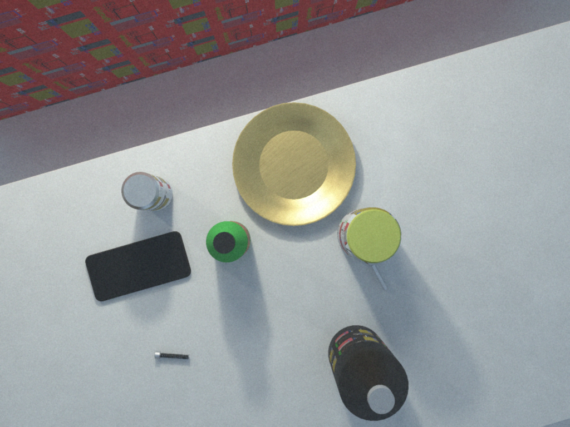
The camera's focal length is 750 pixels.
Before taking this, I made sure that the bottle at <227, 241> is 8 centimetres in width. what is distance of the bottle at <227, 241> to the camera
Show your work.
Actual size ≈ 8.0 cm (your figure)
Edges: (206, 241), (250, 241)
Size in the image = 250 - 206 = 44 px
Distance = focal length * actual size / size in the image = 750 * 8.0 / 44 = 136.4 cm
